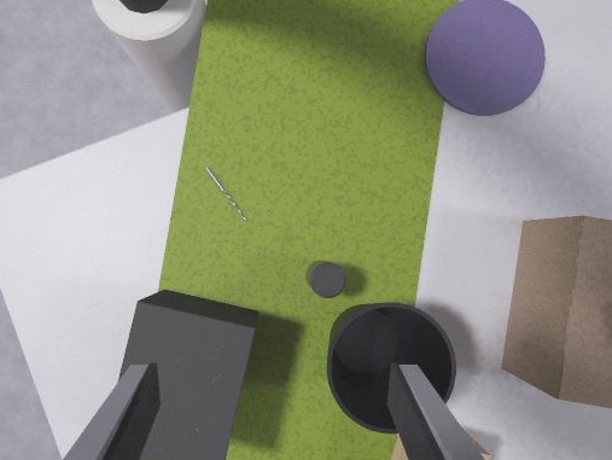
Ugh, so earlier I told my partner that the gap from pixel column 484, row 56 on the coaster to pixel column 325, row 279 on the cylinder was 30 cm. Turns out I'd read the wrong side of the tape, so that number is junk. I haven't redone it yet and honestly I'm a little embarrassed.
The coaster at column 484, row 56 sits 35.9 cm from the camera.
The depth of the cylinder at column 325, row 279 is 30.1 cm.
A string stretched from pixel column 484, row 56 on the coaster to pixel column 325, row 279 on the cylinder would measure 23.9 cm.
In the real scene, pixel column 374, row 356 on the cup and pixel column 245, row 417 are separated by 11.9 cm, point to point.
